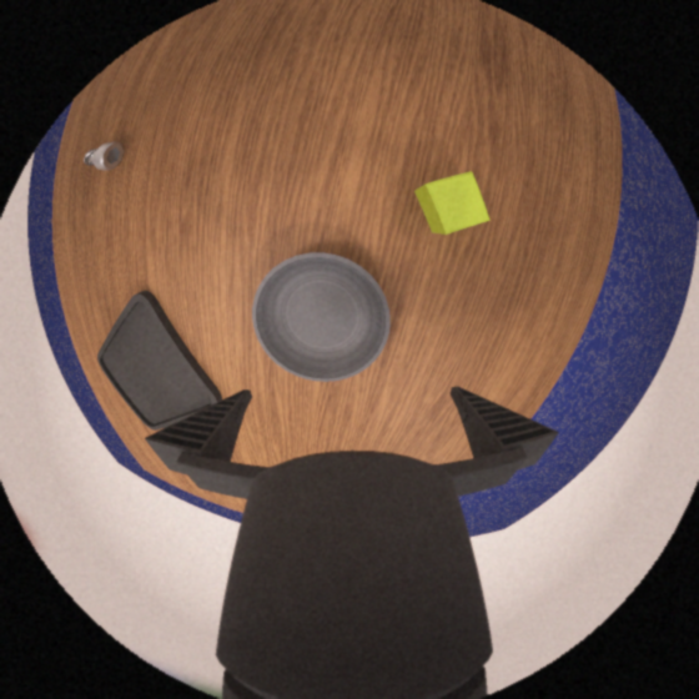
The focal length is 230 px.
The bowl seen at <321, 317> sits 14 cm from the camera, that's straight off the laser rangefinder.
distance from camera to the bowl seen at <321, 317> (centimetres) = 14
